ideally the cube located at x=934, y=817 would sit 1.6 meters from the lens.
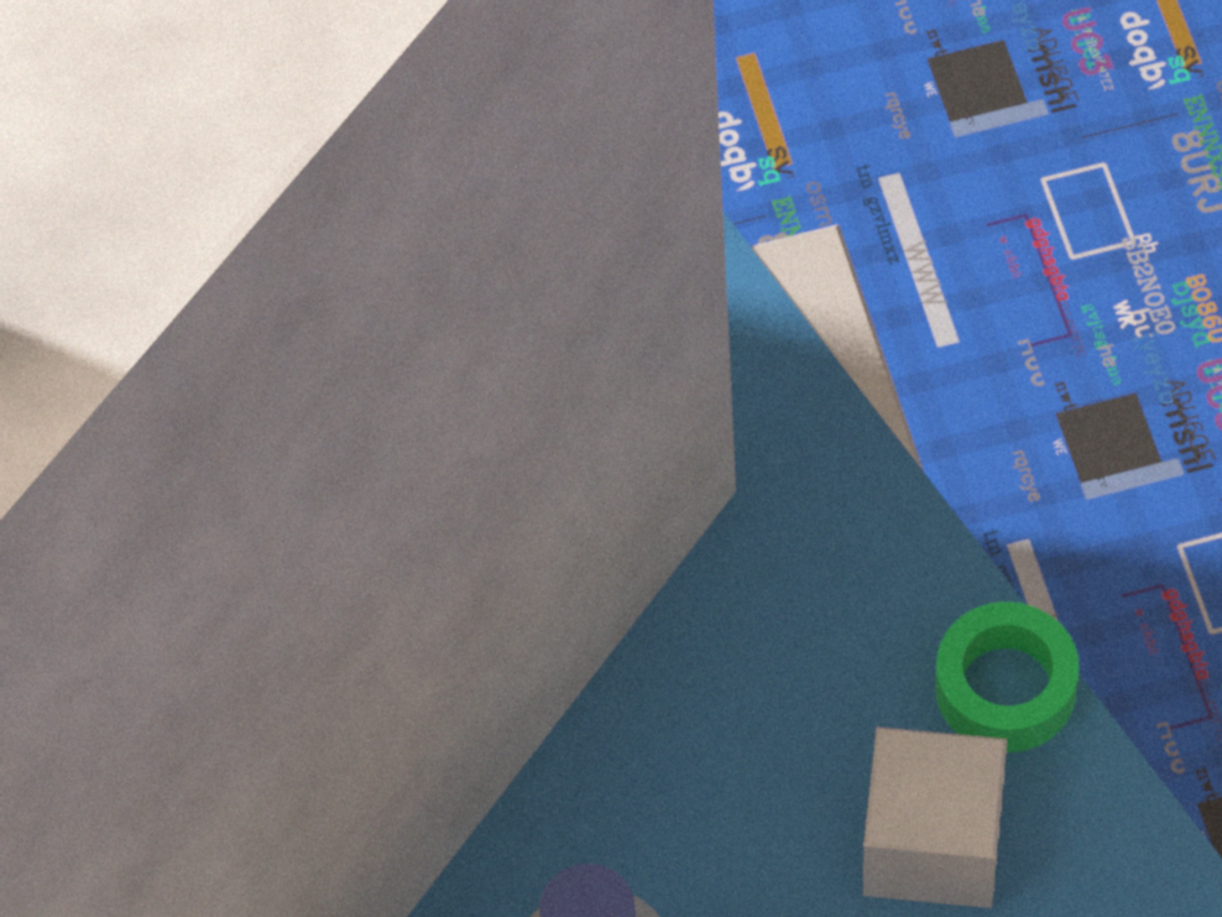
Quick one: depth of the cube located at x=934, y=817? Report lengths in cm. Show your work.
True span ≈ 4.5 cm
Opposite edges: (867, 811), (998, 823)
Span in pixels = sqrt((998 - 867)^2 + (823 - 811)^2) = 132 px
Focal length ≈ 4280 px
Depth = focal length * true span / span in pixels = 4280 * 4.5 / 132 = 145.9 cm
